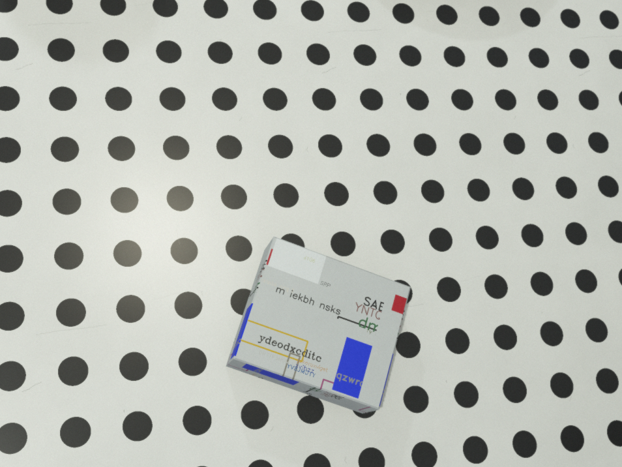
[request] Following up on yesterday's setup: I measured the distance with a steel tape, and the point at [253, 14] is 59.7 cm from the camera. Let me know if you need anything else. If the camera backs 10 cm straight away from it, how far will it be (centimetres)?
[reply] That comes to 69.7 cm.
